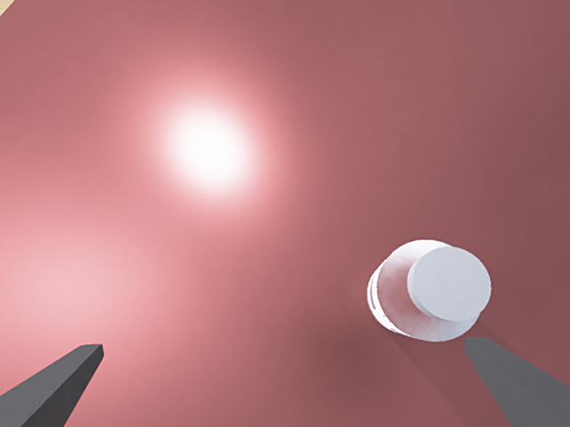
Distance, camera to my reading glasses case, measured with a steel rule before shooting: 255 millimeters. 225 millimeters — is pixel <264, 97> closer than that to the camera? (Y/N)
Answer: N
